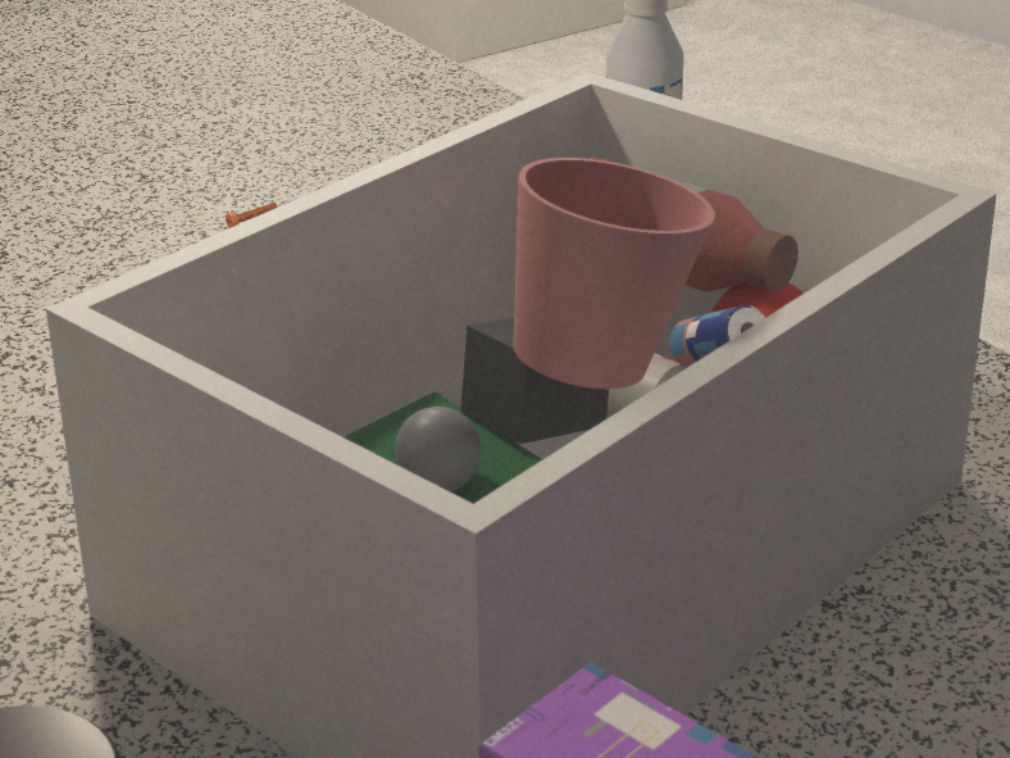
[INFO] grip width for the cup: 7 centimetres
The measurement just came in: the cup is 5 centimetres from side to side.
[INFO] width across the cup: 5 centimetres
